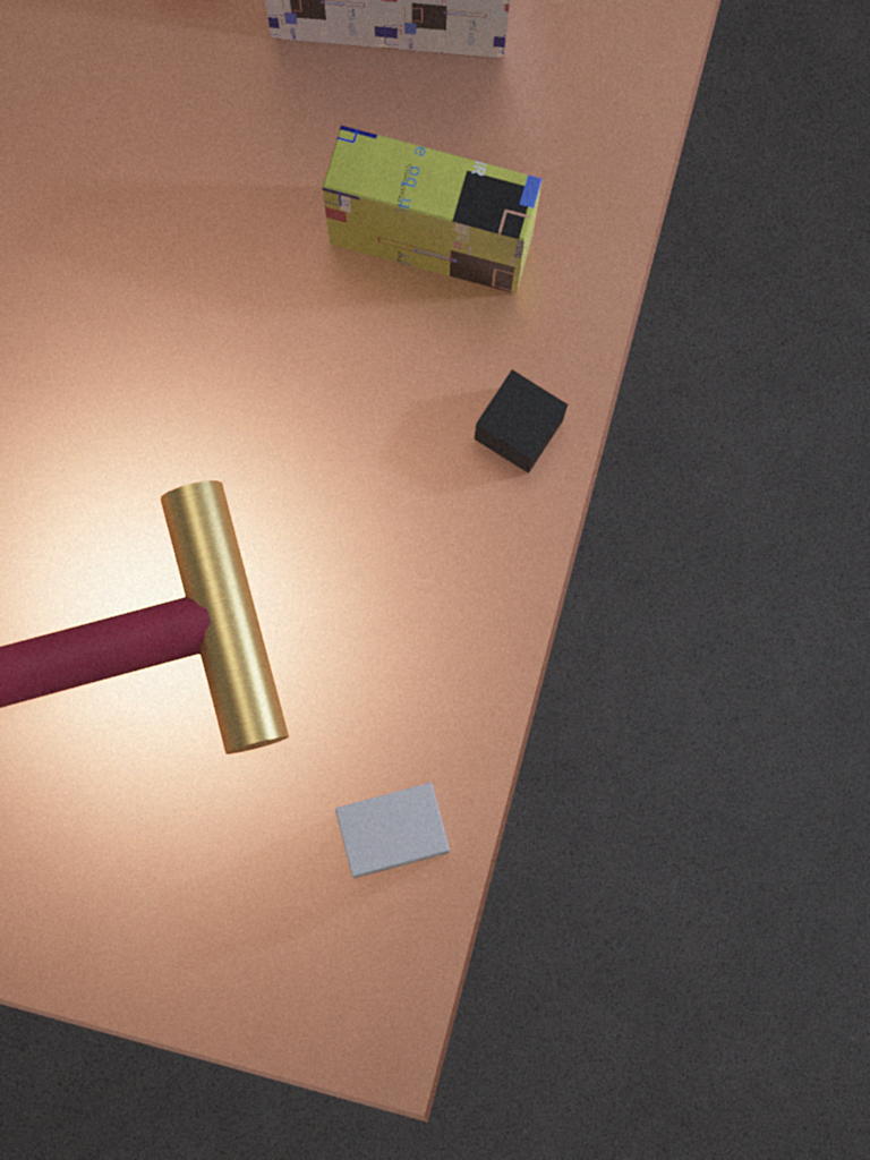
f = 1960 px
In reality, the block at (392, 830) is 3.9 centimetres wide.
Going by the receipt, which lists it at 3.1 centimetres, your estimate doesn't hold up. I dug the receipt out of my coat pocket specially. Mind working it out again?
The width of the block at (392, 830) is 3.1 centimetres.
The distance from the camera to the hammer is 63.1 centimetres.
